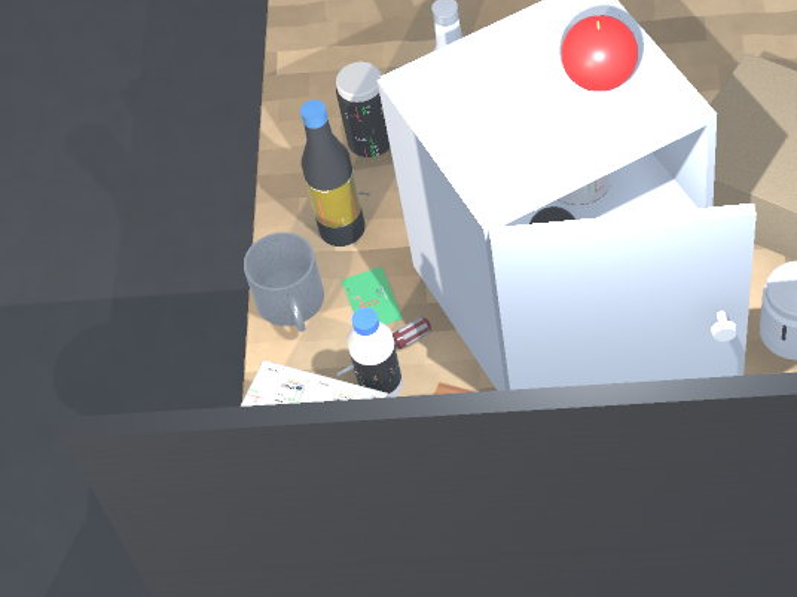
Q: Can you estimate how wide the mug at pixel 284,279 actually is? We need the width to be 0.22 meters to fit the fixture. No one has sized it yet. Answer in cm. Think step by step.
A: Depth: about 208.2 cm
Opposite edges: (253, 294), (318, 272)
Apparent size = sqrt((318 - 253)^2 + (294 - 272)^2) = 69 px
Focal length: about 1720 px
Actual size = depth * apparent size / focal length = 208.2 * 69 / 1720 = 8.4 cm
